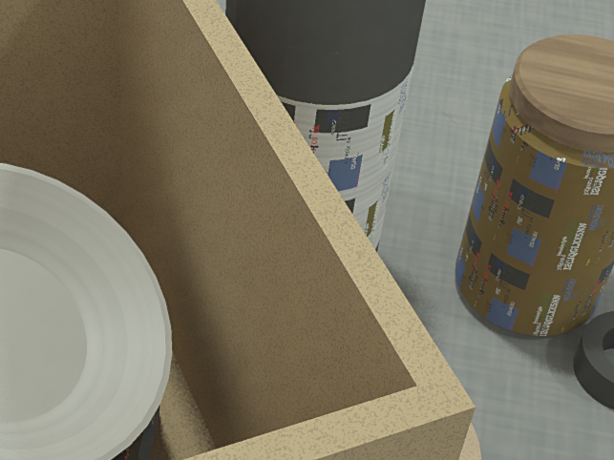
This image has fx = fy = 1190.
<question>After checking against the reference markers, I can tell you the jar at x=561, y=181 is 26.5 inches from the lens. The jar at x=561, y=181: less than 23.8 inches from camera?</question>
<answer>no</answer>
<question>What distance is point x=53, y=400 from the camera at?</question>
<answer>around 23.1 inches</answer>
